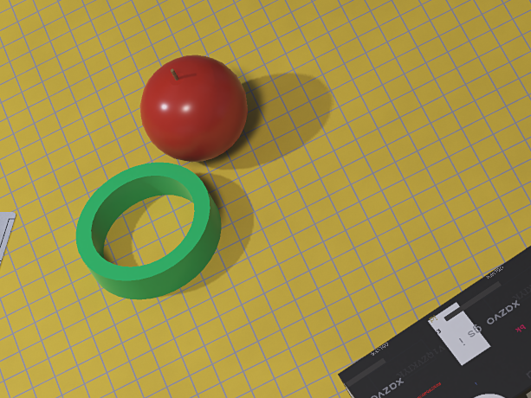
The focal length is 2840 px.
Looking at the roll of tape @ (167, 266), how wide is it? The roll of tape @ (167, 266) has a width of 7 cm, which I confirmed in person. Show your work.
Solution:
Physical size ≈ 7.0 cm (given)
No estimate is needed, so the answer is 7.0 cm.
